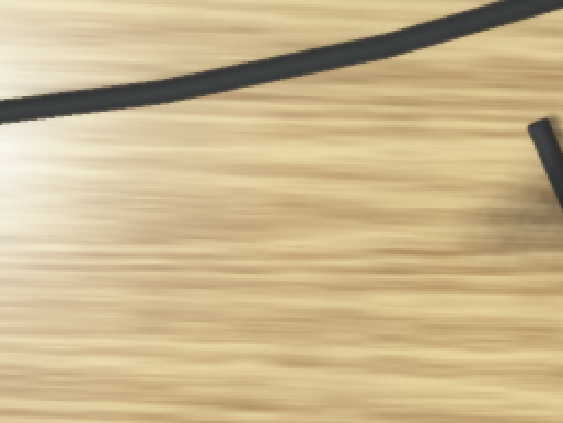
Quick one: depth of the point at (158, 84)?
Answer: 24 centimeters
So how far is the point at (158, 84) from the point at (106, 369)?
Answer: 8 centimeters
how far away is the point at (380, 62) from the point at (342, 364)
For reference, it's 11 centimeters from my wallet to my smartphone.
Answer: 8 centimeters
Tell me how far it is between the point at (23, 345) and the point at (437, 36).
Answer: 14 centimeters
